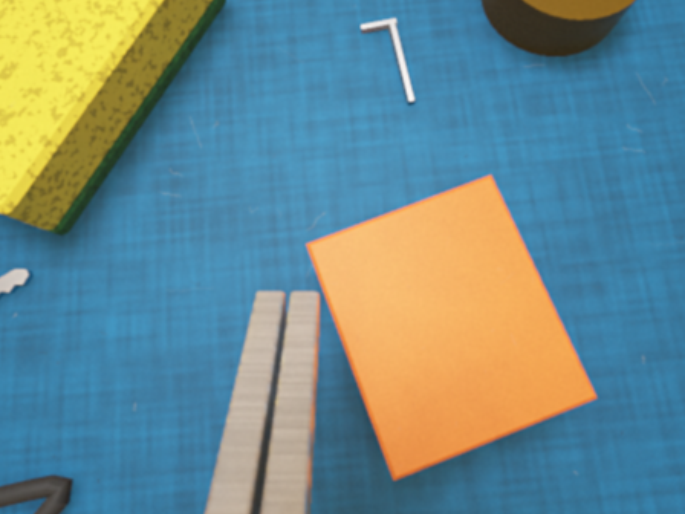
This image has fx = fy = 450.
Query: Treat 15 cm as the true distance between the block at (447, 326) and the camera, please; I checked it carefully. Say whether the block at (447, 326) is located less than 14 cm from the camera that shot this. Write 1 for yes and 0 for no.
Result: 0
